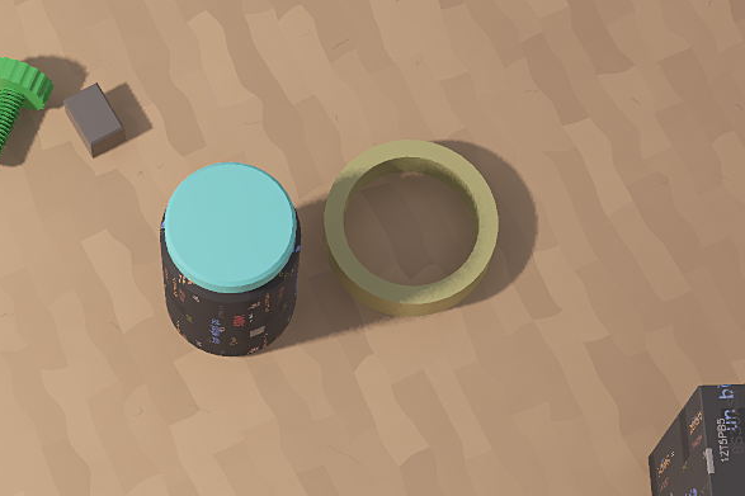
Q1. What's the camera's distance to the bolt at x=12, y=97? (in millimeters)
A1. 1307 mm

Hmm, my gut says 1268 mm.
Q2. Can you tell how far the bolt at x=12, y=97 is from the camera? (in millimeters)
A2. 1307 mm

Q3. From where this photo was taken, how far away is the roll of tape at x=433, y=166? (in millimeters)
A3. 1307 mm

